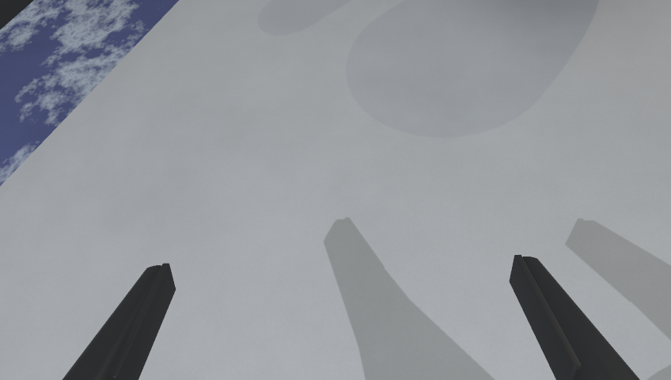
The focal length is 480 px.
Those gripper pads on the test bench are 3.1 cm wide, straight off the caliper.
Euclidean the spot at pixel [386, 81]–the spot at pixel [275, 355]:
13.9 cm
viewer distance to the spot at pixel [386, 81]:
23.8 cm
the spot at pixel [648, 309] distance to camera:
16 cm
